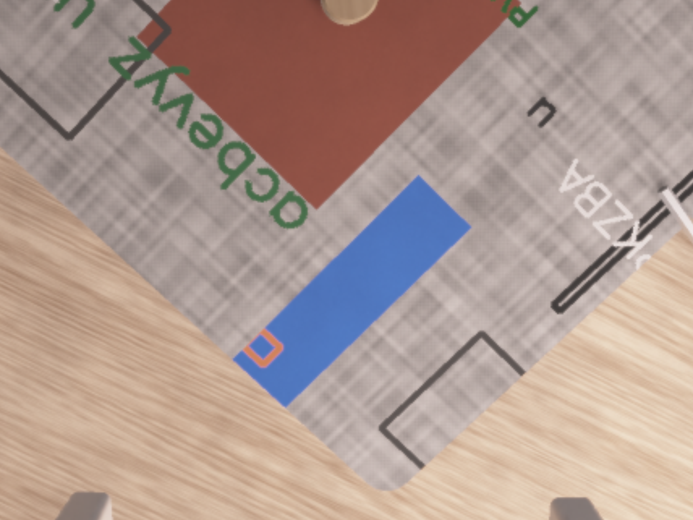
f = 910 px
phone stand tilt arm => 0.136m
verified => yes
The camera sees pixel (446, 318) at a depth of 0.456m.
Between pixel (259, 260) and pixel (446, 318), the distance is 0.097m.
